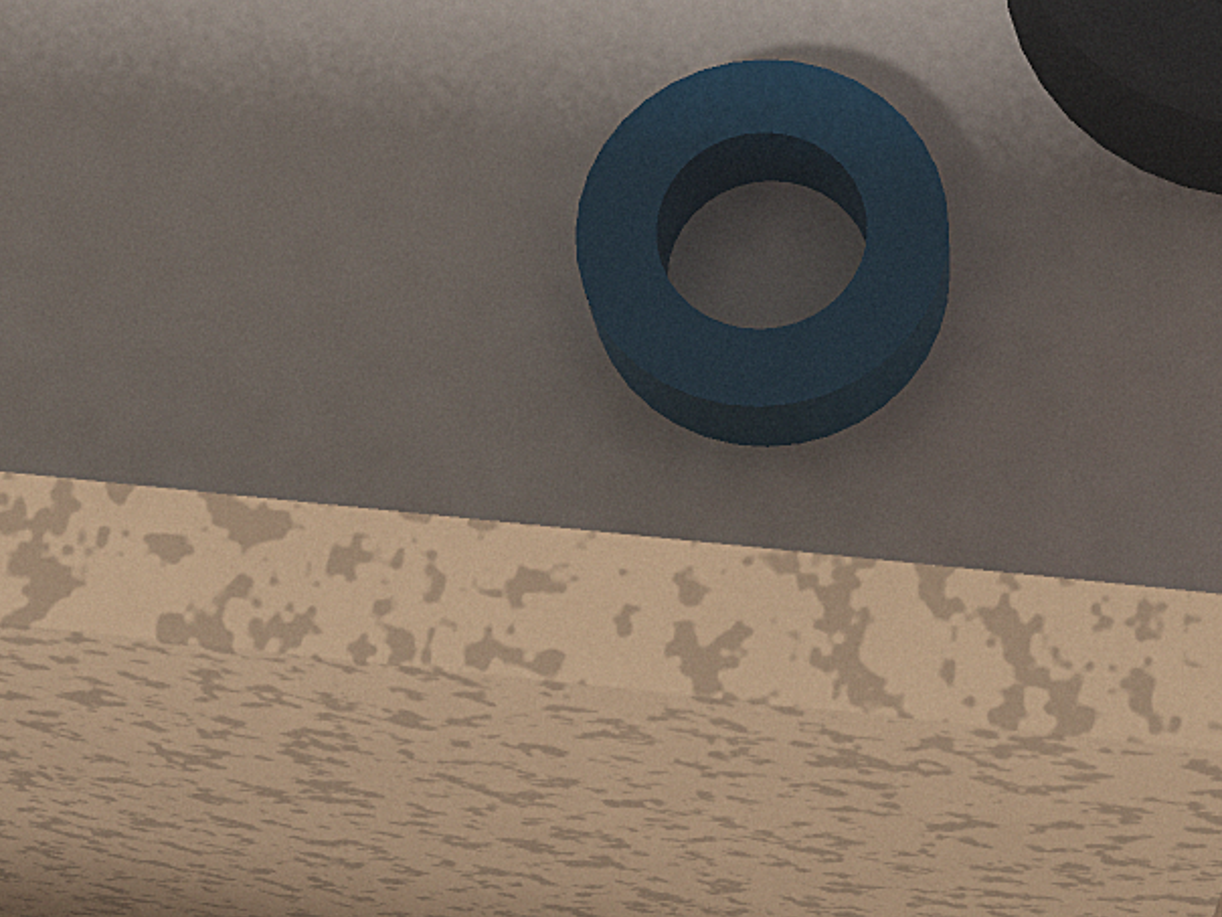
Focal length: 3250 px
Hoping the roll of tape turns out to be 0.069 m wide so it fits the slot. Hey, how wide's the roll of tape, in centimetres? 5.6 centimeters
